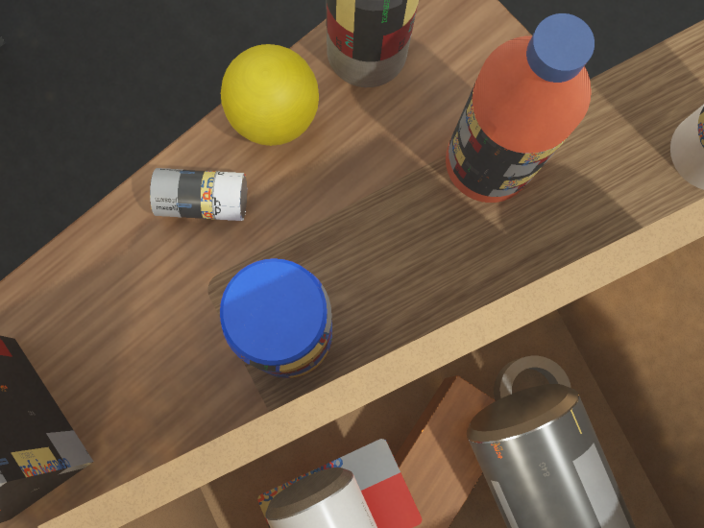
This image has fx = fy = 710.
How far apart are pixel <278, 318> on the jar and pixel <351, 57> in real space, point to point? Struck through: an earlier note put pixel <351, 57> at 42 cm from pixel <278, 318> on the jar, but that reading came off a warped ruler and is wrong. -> around 21.3 cm
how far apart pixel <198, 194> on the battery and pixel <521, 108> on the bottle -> around 21.8 cm
